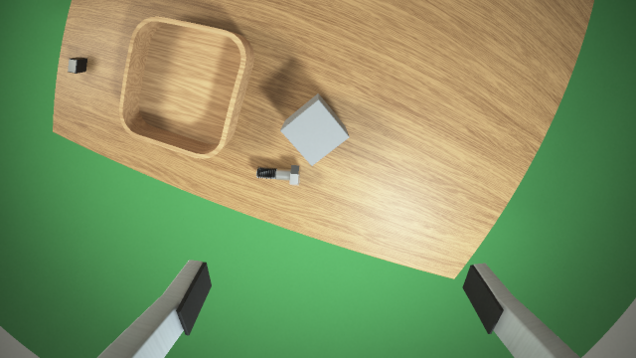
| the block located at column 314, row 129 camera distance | 31.3 centimeters. |
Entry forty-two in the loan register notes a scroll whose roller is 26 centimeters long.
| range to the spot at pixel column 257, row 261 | 126.5 centimeters. |
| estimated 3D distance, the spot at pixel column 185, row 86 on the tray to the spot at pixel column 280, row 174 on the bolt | 17.3 centimeters. |
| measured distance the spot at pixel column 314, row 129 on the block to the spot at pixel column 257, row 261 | 107.7 centimeters. |
